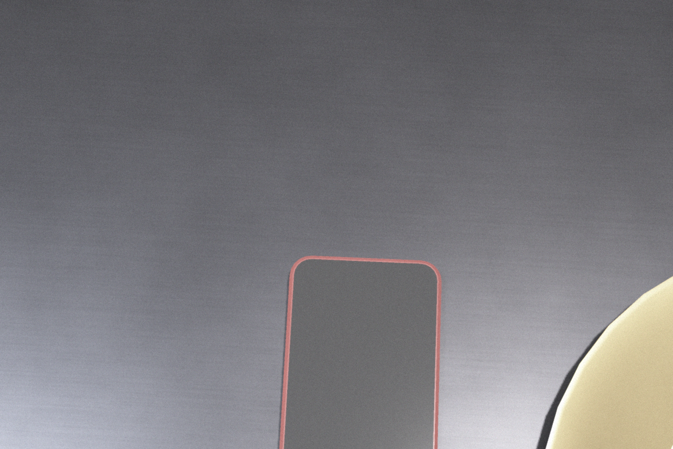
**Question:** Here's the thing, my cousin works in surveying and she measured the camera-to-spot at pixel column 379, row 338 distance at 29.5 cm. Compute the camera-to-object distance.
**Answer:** 29.5 cm

